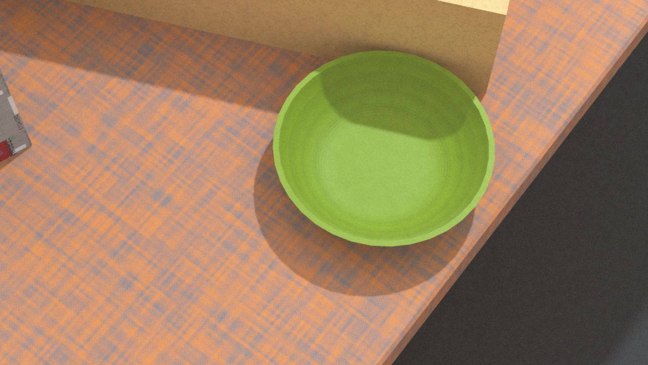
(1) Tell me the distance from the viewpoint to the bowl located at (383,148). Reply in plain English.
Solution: Close to 64.2 centimetres.
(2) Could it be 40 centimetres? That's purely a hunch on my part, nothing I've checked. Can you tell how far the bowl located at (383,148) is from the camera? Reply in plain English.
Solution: Estimated at 64.2 centimetres.
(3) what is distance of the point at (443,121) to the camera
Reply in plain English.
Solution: Estimated at 64.3 centimetres.
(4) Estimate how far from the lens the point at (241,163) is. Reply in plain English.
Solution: 64.1 centimetres.
